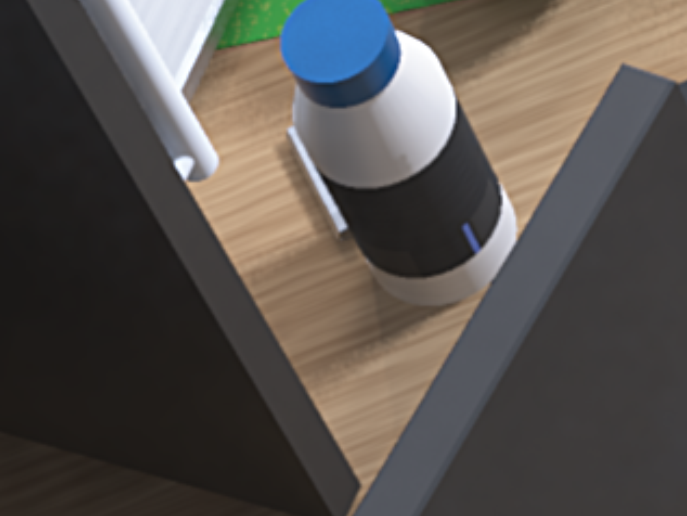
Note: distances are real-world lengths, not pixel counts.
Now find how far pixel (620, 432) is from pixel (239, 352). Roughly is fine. Approx. 0.3 metres
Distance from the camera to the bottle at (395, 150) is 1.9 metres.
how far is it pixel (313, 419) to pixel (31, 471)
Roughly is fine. Approx. 0.1 metres
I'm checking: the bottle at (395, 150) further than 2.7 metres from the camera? No
